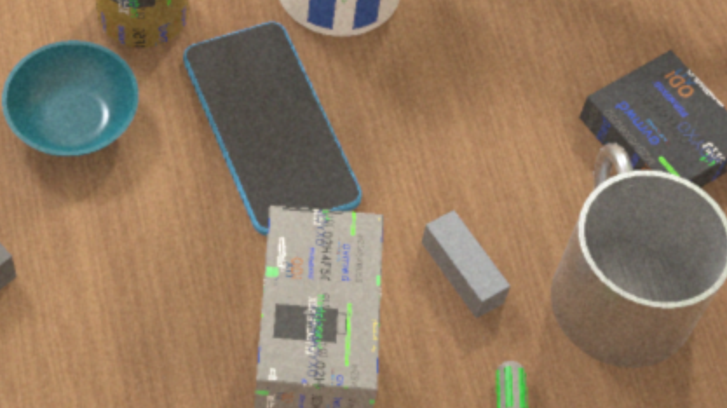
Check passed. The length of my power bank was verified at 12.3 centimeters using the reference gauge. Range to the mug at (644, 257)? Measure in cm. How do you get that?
True size ≈ 11.9 cm
Edges: (592, 356), (681, 178)
Size in the image = √((681 − 592)² + (356 − 178)²) = 199 px
Focal length ≈ 1580 px
Depth = focal length × true size / size in the image = 1580 × 11.9 / 199 = 94.5 cm
